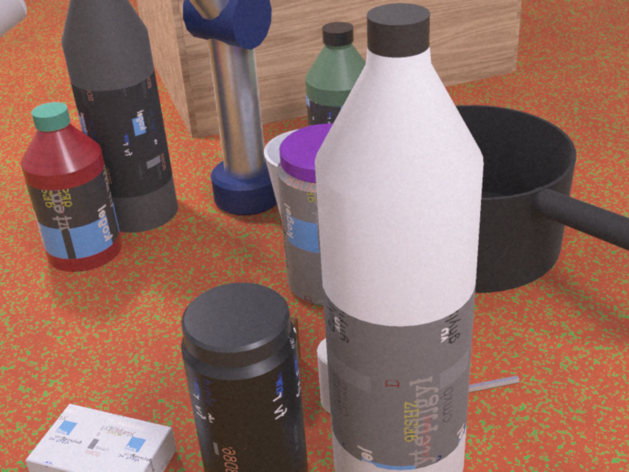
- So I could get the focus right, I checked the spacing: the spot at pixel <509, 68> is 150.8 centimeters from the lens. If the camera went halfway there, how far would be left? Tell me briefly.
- That would be 75.4 centimeters.
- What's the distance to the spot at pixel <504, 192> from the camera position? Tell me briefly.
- 116.5 centimeters from the camera.
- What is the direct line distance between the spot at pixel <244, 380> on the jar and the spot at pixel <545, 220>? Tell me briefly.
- 46.2 centimeters
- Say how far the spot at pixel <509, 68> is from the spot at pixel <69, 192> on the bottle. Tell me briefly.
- I get 84.3 centimeters.
